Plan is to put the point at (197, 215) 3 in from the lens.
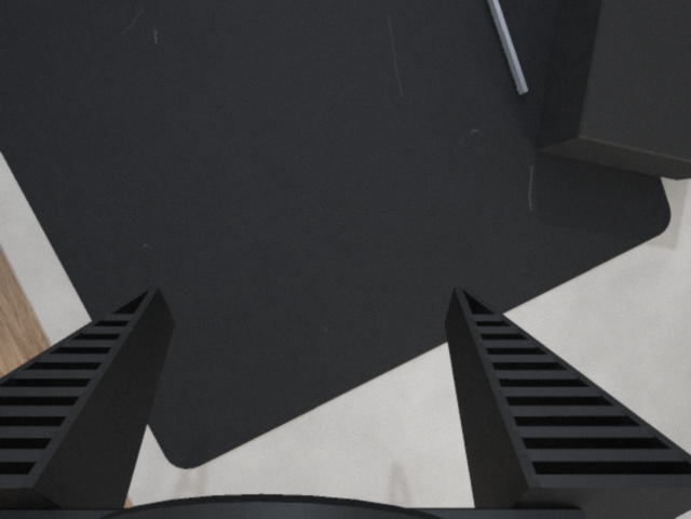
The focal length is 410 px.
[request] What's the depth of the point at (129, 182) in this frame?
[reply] It's about 6.3 in away.
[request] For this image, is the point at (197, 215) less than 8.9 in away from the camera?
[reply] yes
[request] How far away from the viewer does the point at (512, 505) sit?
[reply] Around 2.8 in.
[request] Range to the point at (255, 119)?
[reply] Somewhere near 6.6 in.
